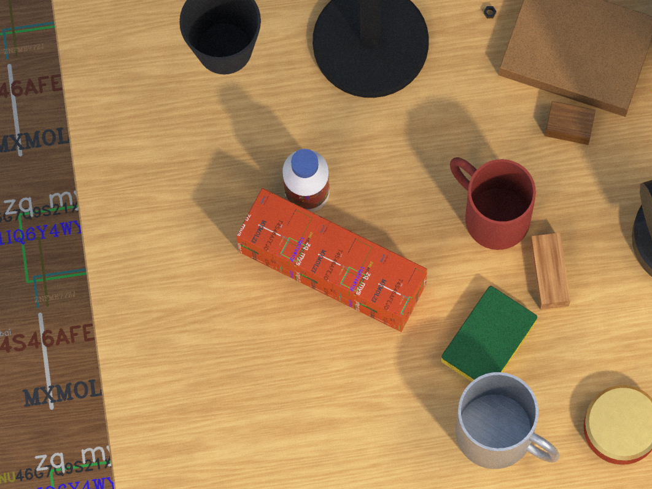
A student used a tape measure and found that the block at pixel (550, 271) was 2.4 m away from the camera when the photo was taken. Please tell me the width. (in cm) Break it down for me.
Distance = 240.0 cm (your figure)
Endpoints: (534, 273), (565, 268)
Apparent size = √((565 − 534)² + (273 − 268)²) = 31 px
Focal length ≈ 2800 px
Physical size = distance × apparent size / focal length = 240.0 × 31 / 2800 = 2.7 cm
